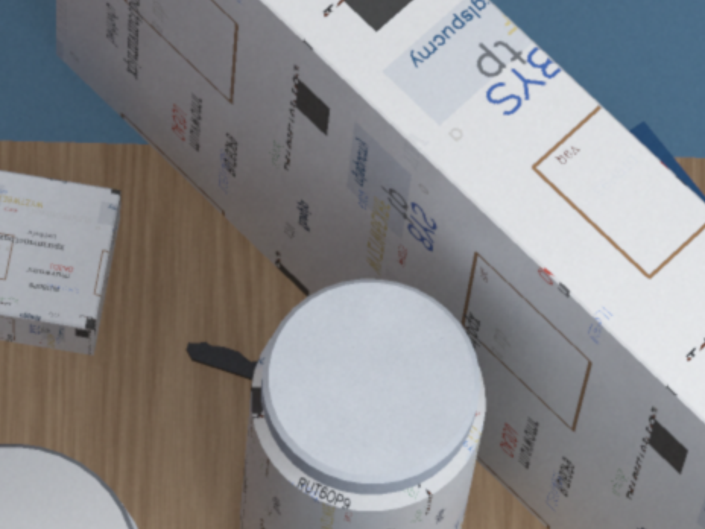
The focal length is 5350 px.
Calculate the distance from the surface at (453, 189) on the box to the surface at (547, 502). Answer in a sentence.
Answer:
I get 0.18 m.
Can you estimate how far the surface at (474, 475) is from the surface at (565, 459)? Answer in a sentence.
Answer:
It's about 0.08 m.
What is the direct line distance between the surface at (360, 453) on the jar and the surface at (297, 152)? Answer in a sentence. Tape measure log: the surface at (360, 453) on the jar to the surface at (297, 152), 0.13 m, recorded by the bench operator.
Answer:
You said it's 0.13 m.
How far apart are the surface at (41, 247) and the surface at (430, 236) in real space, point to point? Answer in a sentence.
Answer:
I get 0.18 m.
